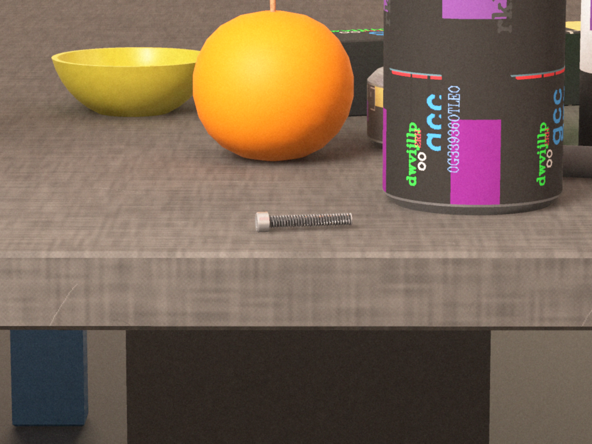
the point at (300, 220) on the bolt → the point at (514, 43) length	112 mm.
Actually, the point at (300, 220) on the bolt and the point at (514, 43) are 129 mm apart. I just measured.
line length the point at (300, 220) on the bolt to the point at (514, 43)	129 mm.
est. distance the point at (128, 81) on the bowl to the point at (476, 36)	351 mm.
